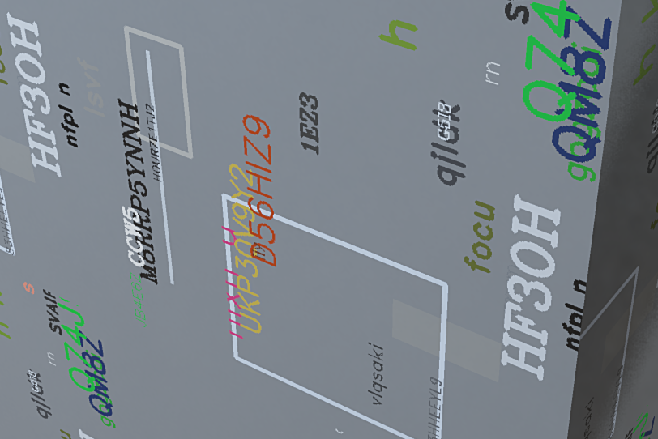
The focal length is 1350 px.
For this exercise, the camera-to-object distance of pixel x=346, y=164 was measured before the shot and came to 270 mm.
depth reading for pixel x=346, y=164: 270 mm.
